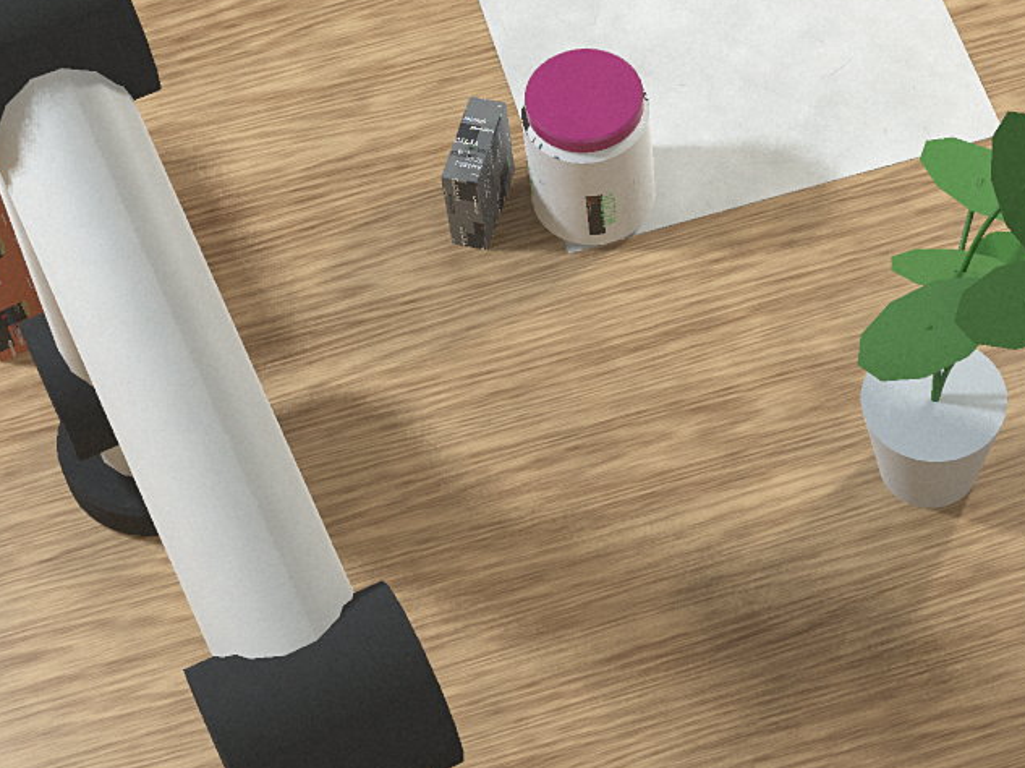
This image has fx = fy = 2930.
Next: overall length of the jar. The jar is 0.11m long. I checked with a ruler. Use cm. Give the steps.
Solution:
Physical span: about 11.0 cm (your figure)
No estimate is needed, so the answer is 11.0 cm.
